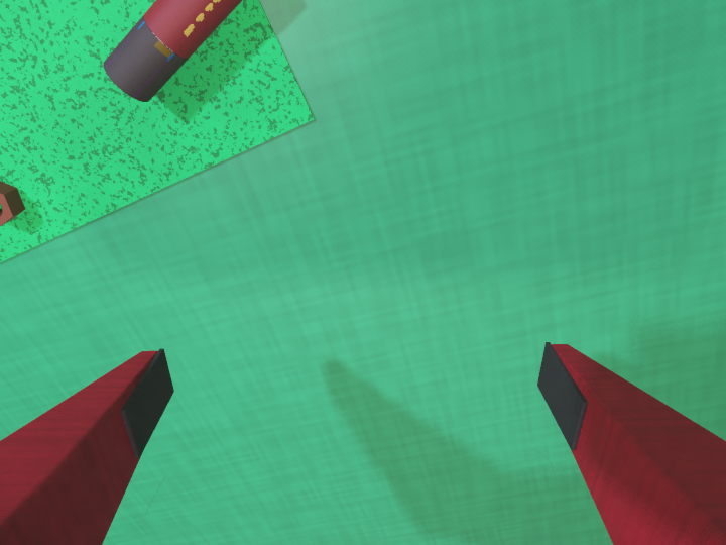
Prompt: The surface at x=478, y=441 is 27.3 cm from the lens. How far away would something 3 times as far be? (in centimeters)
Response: 81.9

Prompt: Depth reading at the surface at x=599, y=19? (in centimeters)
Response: 16.9

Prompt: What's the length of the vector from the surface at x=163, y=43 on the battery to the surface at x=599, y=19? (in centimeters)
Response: 15.3

